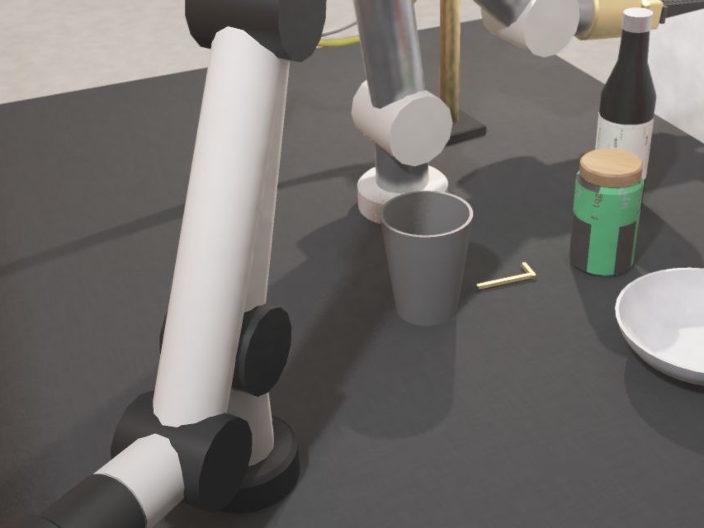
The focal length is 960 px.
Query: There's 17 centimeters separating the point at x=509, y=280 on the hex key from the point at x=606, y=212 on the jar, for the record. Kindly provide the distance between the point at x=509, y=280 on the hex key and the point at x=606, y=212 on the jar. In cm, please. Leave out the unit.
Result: 17
